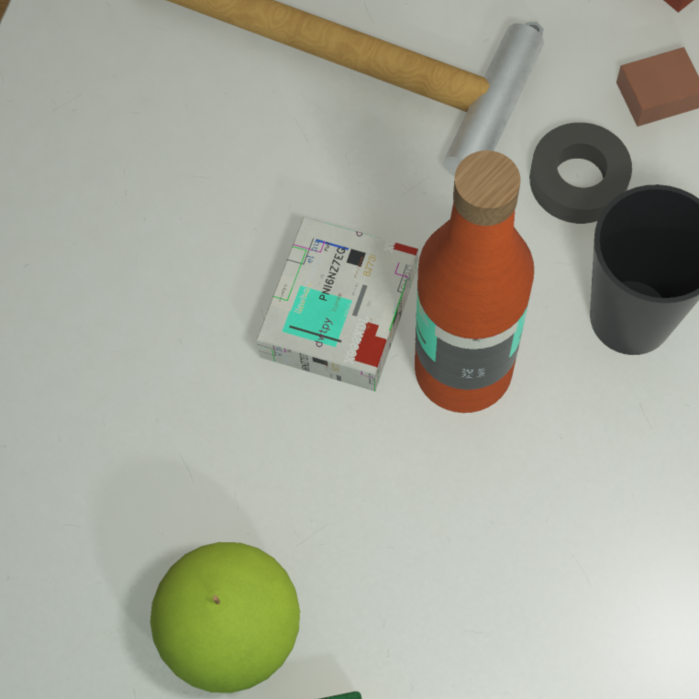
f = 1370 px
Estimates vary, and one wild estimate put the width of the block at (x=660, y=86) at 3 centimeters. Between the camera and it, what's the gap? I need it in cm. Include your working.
True span: about 5.1 cm
Edges: (623, 97), (698, 75)
Apparent span = sqrt((698 - 623)^2 + (97 - 75)^2) = 78 px
Distance = focal length * true span / apparent span = 1370 * 5.1 / 78 = 89.6 cm
